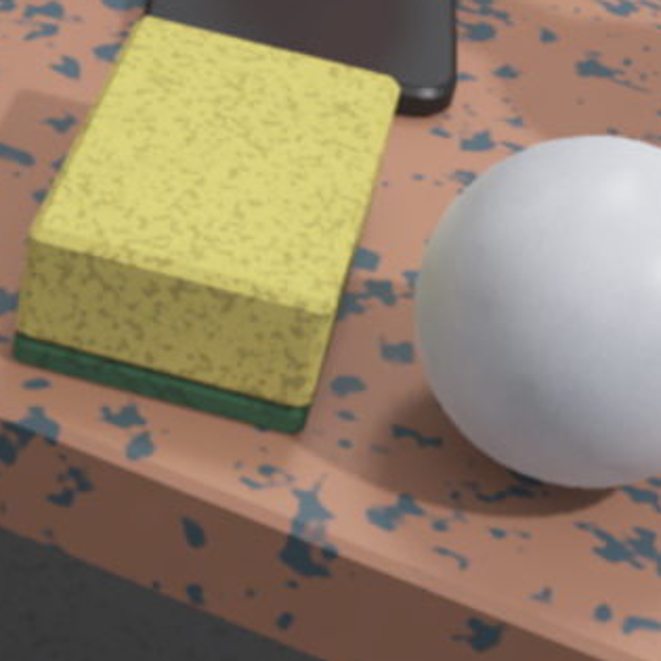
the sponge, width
Around 5.9 cm.
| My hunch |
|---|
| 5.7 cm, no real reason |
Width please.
Around 5.9 cm.
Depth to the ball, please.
Around 42 cm.
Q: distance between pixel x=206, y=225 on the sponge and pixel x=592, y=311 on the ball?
Around 7.8 cm.
